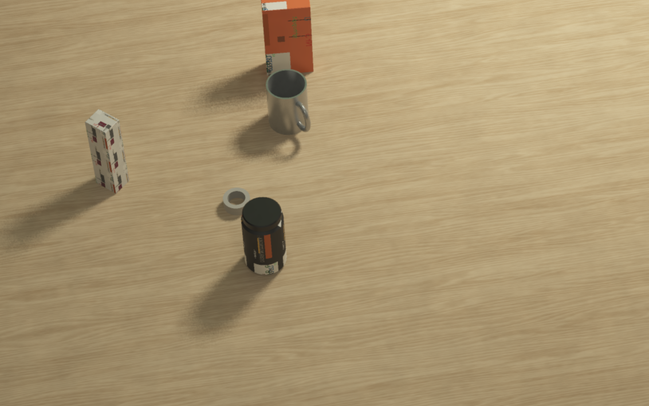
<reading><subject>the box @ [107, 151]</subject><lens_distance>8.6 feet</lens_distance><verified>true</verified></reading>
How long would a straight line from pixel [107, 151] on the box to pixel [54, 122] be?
0.6 feet
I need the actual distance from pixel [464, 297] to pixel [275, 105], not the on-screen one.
1.3 feet
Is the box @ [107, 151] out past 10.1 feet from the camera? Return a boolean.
false
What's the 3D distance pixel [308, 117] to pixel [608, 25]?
1.6 feet
